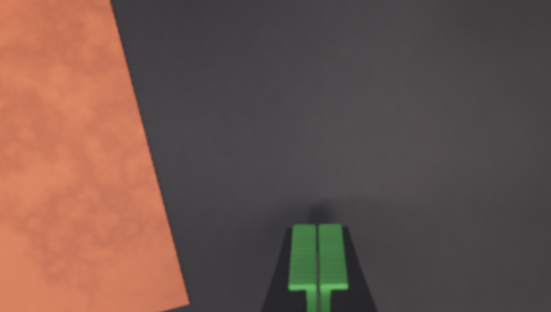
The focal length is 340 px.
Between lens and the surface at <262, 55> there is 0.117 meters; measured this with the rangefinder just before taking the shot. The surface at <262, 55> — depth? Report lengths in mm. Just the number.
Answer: 117
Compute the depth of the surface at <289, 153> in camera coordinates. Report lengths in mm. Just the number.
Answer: 118
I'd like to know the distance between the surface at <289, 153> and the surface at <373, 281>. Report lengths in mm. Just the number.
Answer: 54
